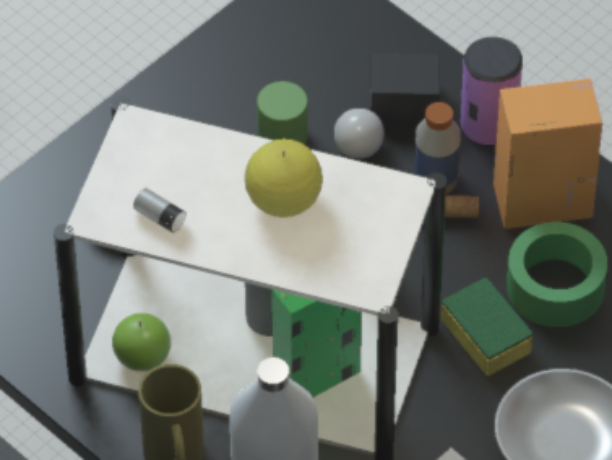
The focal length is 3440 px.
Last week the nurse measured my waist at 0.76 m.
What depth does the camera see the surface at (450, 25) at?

approx. 4.9 m

